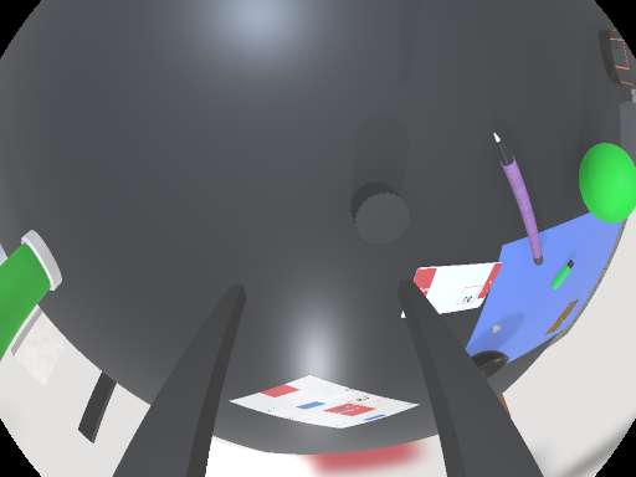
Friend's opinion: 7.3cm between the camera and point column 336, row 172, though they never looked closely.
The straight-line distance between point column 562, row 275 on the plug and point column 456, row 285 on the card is 17.9cm.
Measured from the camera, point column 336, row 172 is 11.2cm away.
